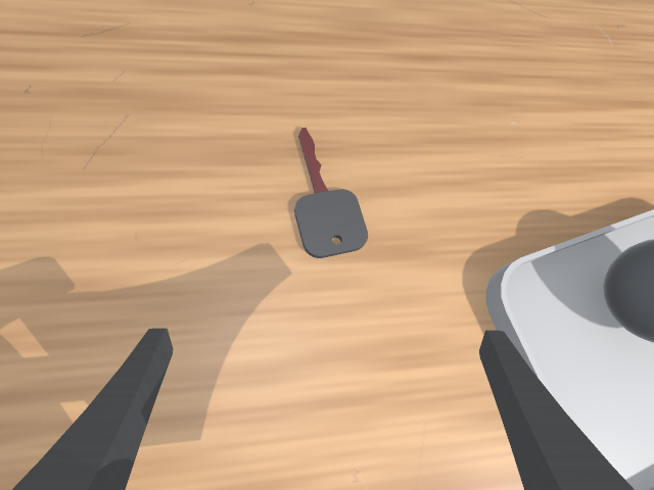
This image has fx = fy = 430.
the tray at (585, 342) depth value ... 6.7in
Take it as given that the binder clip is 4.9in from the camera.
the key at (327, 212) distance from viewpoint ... 6.7in
